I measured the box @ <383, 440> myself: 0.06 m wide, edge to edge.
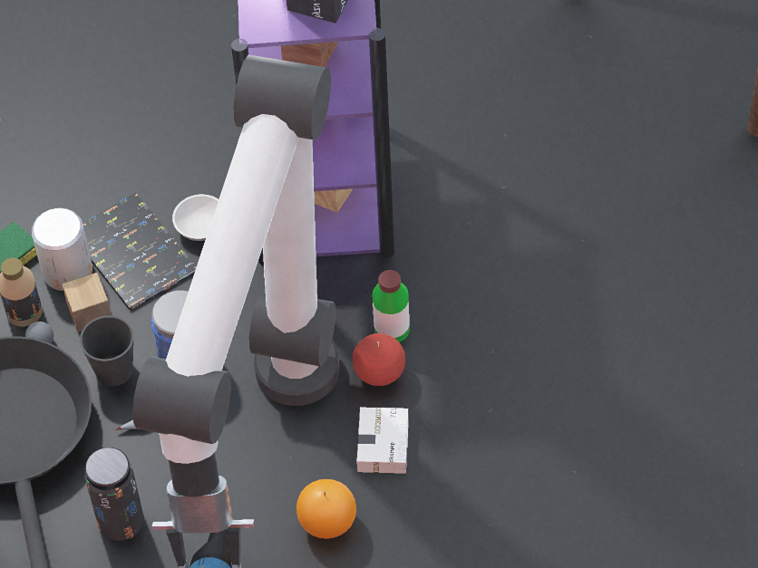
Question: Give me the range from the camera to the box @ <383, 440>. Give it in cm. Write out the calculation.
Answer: True size ≈ 6.0 cm (as stated)
Endpoints: (358, 439), (407, 441)
Size in the image = √((407 - 358)² + (441 - 439)²) = 49 px
Focal length ≈ 2300 px
Distance = focal length · true size / size in the image = 2300 · 6.0 / 49 = 281.6 cm
